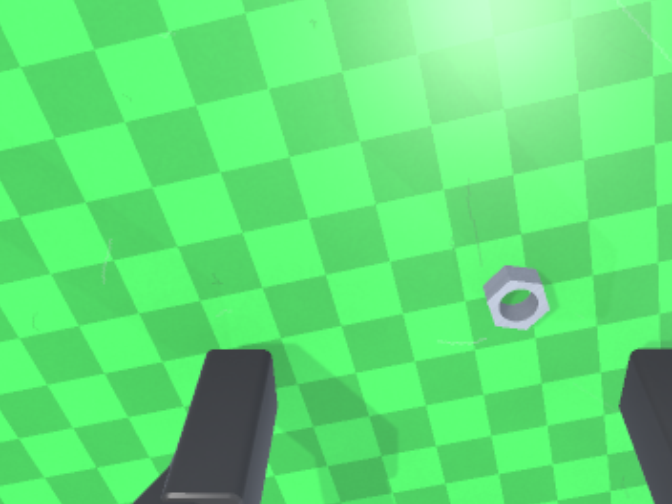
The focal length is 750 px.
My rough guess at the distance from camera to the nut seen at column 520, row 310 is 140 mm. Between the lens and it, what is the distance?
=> roughly 131 mm
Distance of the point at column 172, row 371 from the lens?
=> roughly 141 mm
